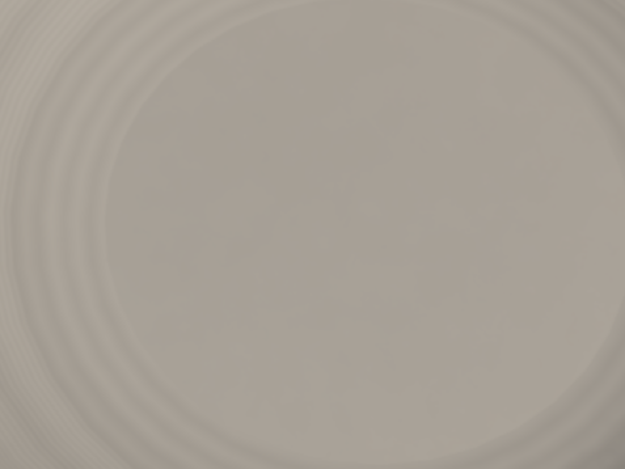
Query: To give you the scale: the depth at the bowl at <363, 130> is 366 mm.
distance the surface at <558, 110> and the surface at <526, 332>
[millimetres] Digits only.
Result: 43
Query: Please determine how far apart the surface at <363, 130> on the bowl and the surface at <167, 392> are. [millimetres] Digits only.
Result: 59
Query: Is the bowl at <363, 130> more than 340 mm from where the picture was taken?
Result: yes
